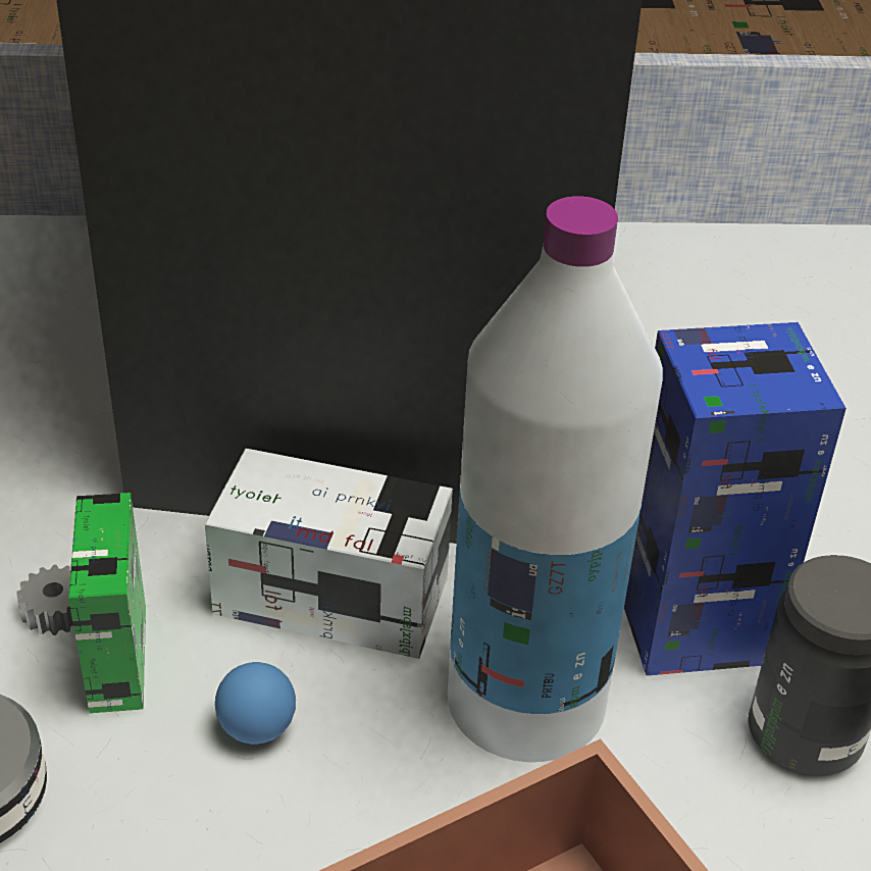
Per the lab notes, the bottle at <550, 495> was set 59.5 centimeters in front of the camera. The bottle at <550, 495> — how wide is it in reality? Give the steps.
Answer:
Depth ≈ 59.5 cm (your figure)
Edges: (461, 463), (642, 493)
Span in the image = √((642 − 461)² + (493 − 463)²) = 183 px
Focal length ≈ 1480 px
Real span = depth × span in the image / focal length = 59.5 × 183 / 1480 = 7.4 cm
